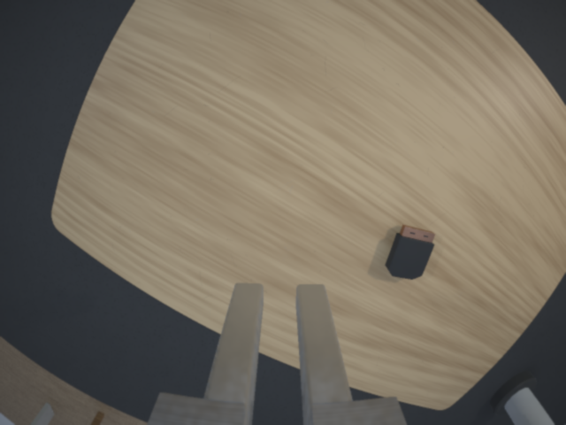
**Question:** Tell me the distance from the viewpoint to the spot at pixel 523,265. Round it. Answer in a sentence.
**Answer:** The distance from the camera to the spot at pixel 523,265 is 24 cm.

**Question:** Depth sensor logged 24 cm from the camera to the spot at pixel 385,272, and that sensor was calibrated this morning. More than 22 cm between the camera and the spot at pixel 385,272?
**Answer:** yes

